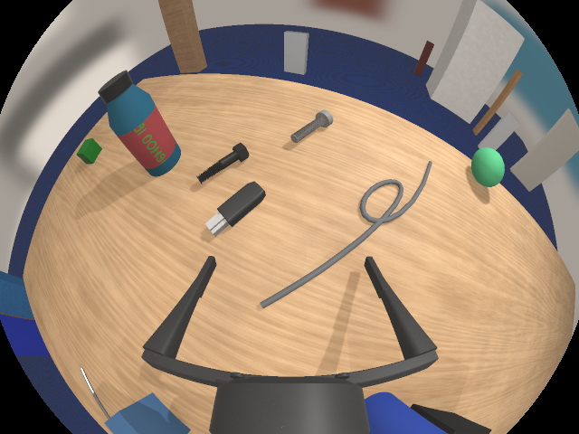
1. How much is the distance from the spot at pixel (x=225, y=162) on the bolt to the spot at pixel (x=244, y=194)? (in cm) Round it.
4 cm
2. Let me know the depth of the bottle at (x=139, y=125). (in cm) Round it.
11 cm
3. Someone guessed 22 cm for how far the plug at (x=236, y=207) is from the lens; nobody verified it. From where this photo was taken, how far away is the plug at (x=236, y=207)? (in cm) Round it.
14 cm
